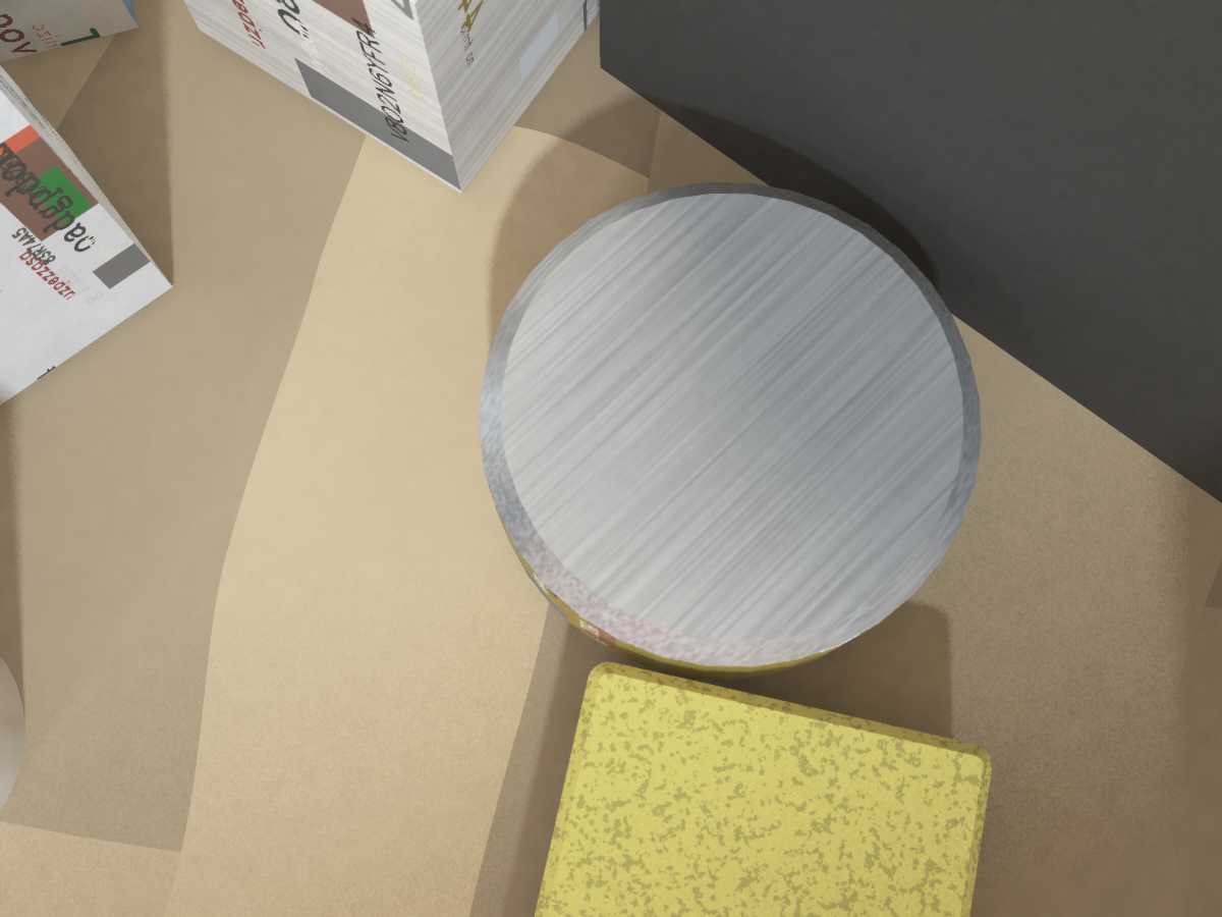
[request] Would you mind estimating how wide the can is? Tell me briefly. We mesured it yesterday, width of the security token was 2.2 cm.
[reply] The can measures 8.4 cm across.
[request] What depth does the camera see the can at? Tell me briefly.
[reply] The distance between the lens and the can is 21.9 cm.
